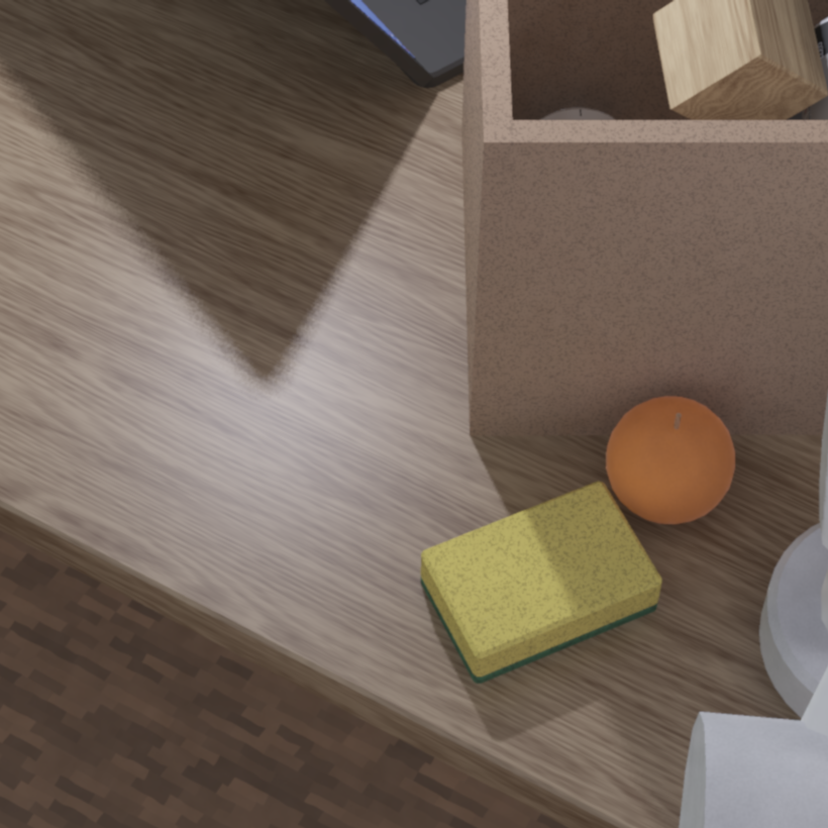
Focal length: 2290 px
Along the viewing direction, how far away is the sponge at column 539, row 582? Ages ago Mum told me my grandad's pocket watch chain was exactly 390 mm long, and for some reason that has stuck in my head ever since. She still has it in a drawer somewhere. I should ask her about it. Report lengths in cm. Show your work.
Real size ≈ 10.0 cm
Edge pixels: (441, 621), (638, 539)
Apparent size = √((638 - 441)² + (621 - 539)²) = 213 px
Depth = focal length × real size / apparent size = 2290 × 10.0 / 213 = 107.5 cm
